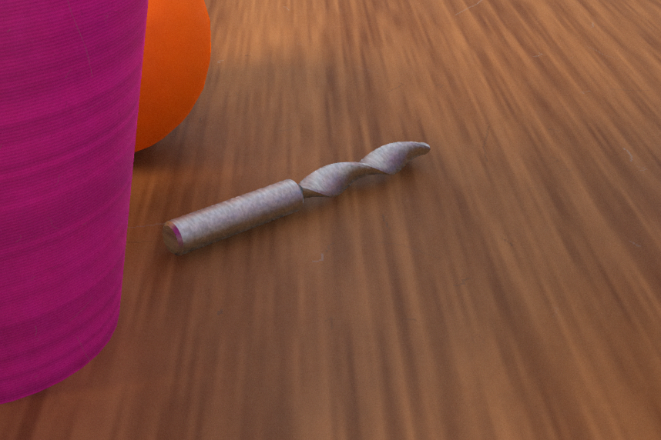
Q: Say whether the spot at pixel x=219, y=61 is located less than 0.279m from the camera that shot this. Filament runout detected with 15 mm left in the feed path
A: no
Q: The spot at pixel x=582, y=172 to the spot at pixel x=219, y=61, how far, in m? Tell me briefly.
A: Around 0.139m, point to point.
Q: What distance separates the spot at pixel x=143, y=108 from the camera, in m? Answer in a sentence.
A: The camera is 0.241m from the spot at pixel x=143, y=108.
